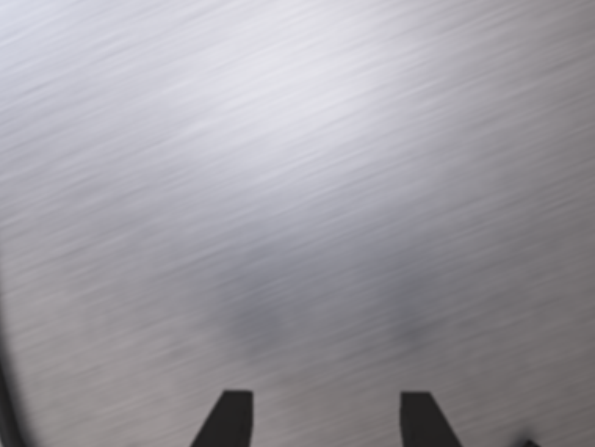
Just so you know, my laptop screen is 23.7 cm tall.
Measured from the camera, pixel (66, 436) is 16.9 cm away.
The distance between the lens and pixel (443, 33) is 14.2 cm.
